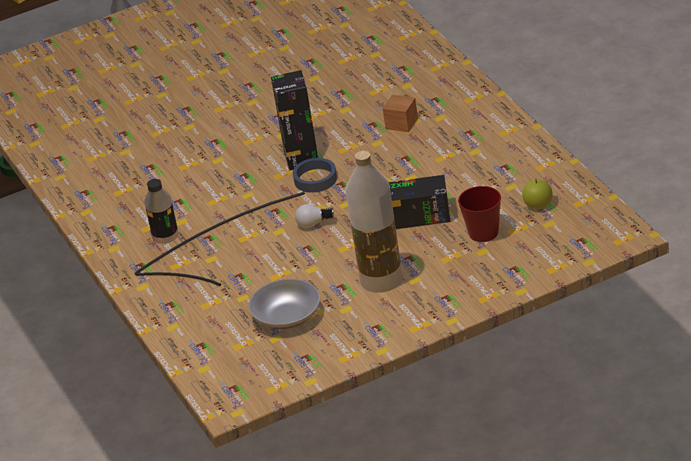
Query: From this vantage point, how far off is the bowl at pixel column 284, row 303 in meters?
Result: around 5.04 meters
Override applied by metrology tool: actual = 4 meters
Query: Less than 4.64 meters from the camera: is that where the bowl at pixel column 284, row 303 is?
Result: yes
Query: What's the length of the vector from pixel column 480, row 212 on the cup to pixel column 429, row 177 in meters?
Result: around 0.15 meters
